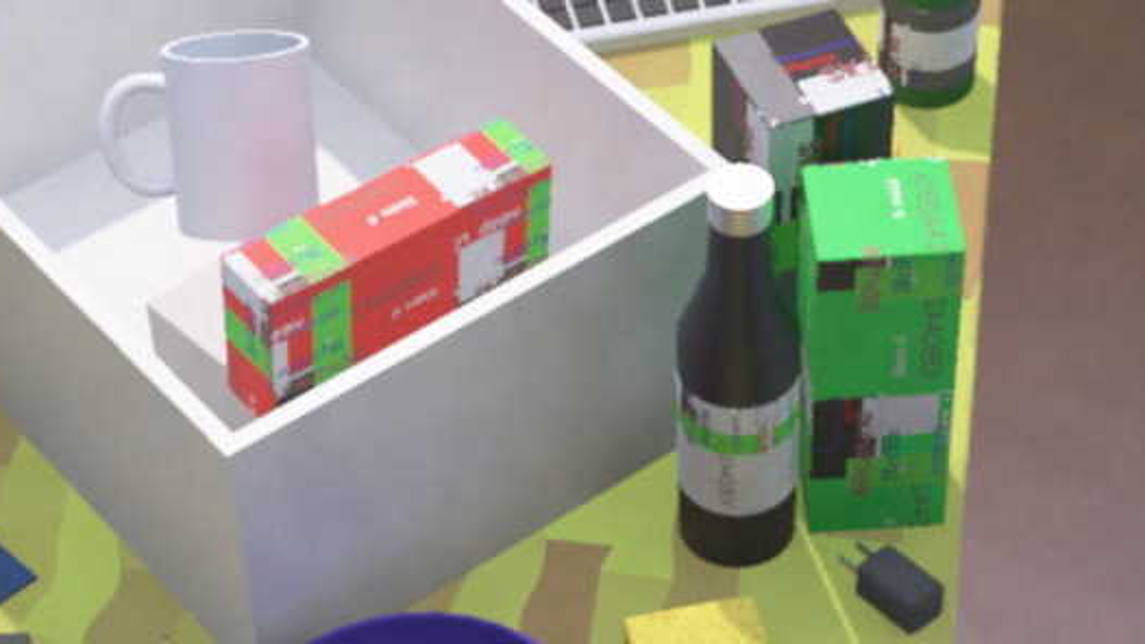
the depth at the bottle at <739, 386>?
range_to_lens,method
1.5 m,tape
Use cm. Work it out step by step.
Depth ≈ 150.0 cm (from the question)
There's nothing to calculate: the depth is 150.0 cm.
